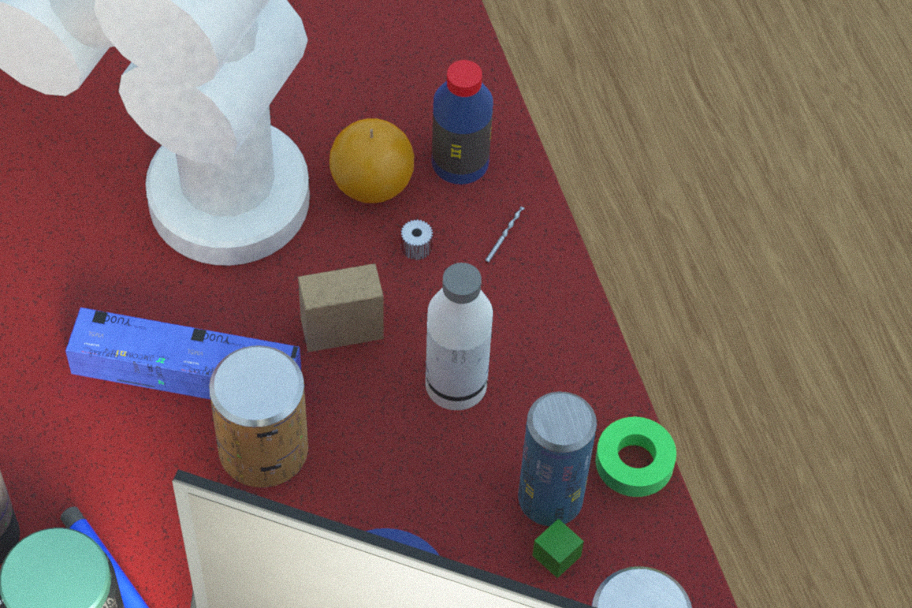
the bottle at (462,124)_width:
0.05 metres
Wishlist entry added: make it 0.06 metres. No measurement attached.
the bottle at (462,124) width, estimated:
0.05 metres
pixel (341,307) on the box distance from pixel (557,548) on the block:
0.27 metres
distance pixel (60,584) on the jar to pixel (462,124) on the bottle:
0.55 metres
